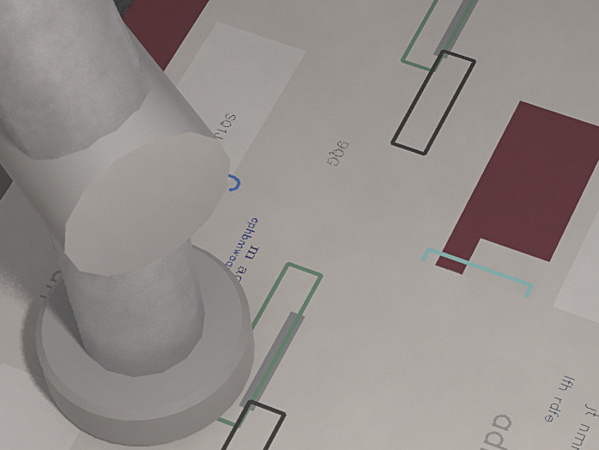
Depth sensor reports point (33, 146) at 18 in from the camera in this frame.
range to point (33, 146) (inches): 18
